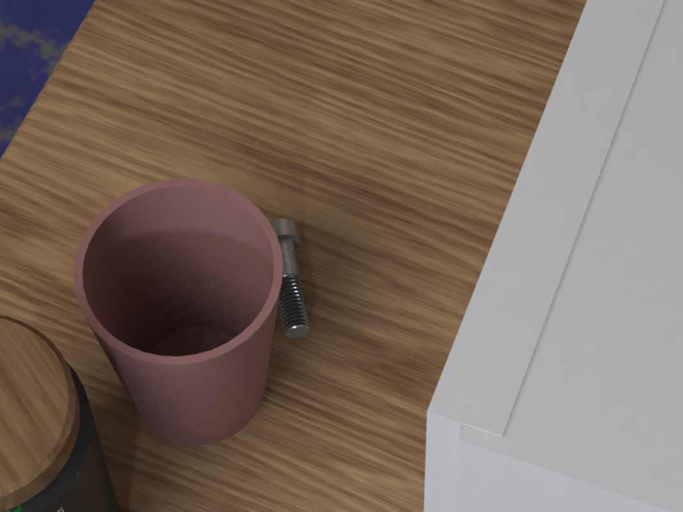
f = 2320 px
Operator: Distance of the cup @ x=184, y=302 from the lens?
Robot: 0.849 meters.
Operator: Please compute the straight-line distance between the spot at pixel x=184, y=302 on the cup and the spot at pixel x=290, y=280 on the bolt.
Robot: 0.042 meters.
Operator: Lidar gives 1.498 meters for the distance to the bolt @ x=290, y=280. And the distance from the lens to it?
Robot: 1.498 meters.
